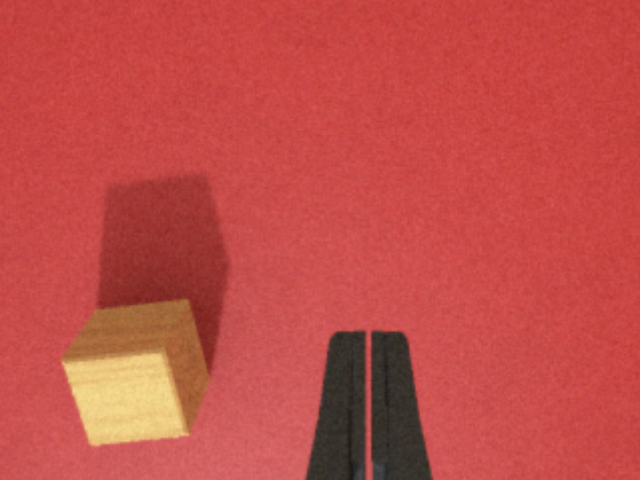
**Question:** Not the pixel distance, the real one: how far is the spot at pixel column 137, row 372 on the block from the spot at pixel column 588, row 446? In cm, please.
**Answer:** 14.1 cm

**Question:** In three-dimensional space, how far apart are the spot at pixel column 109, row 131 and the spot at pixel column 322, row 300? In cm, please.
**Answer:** 7.7 cm

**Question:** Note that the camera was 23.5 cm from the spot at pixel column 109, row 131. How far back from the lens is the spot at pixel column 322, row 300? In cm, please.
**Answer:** 25.1 cm

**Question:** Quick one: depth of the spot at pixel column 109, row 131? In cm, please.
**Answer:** 23.5 cm

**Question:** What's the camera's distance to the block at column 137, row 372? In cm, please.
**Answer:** 23.2 cm

